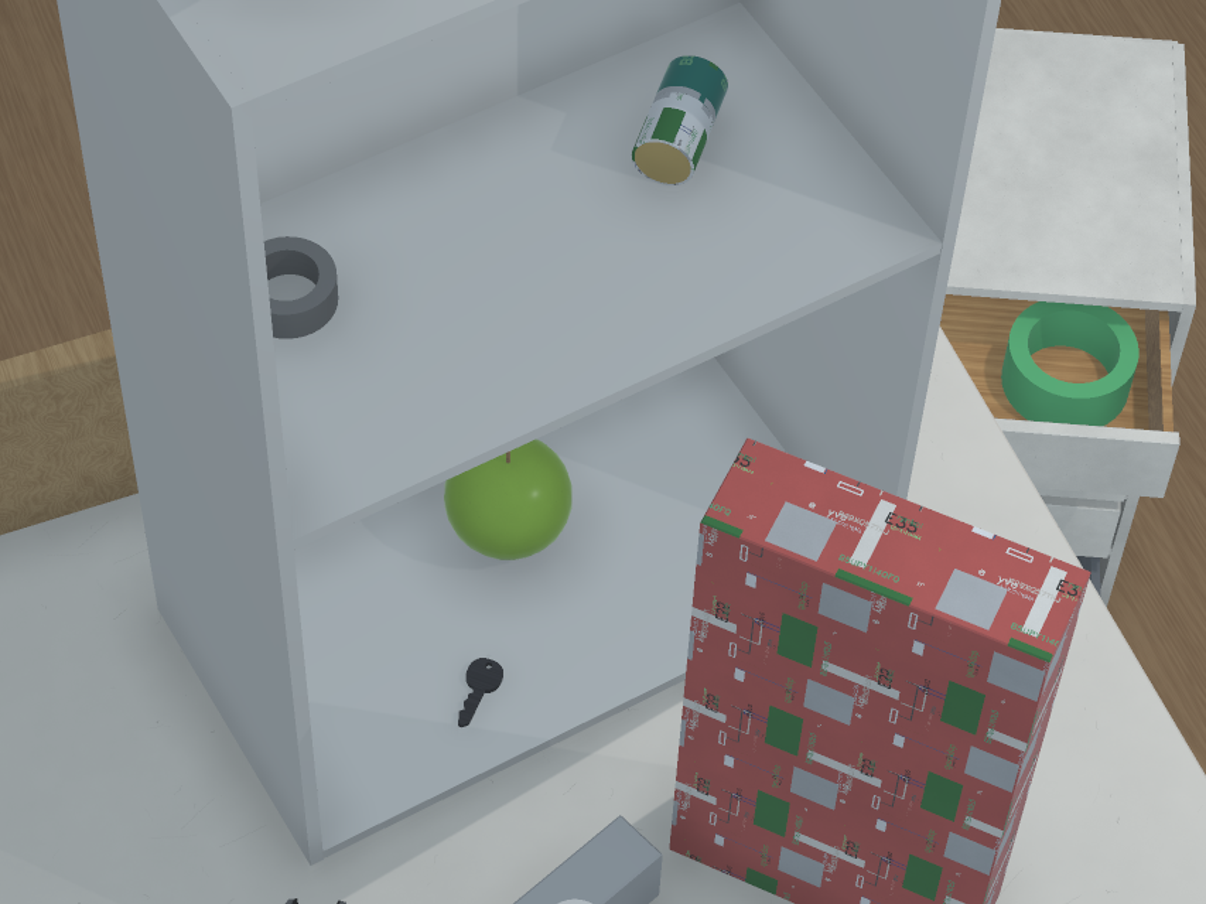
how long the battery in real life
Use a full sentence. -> The true length of the battery, not its pixel size, is 7 cm.
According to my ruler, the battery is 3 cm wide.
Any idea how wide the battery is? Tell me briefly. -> Edge to edge, the battery spans 3 cm.
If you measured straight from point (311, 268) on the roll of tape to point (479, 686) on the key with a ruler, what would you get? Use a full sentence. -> The distance from point (311, 268) on the roll of tape to point (479, 686) on the key is 31 cm.
